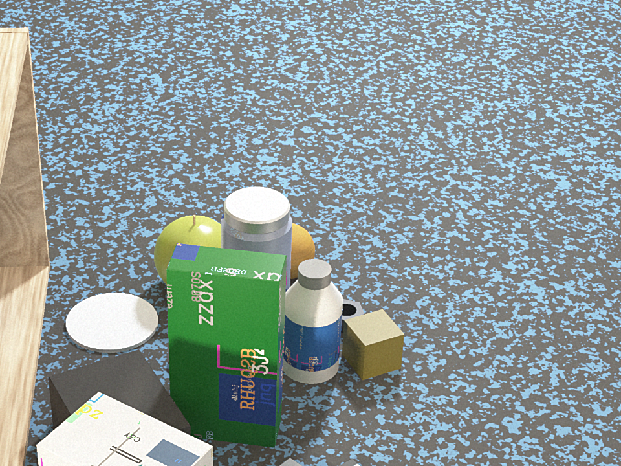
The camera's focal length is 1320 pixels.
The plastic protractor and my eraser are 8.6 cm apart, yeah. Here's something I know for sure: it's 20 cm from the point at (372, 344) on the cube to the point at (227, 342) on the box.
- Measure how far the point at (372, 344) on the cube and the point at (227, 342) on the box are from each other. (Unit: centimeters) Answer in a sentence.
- That's given as 20 cm.
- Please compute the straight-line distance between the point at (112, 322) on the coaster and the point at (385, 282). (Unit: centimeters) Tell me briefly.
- 32.4 cm
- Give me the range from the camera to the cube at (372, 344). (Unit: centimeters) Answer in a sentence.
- That's 139.4 cm.
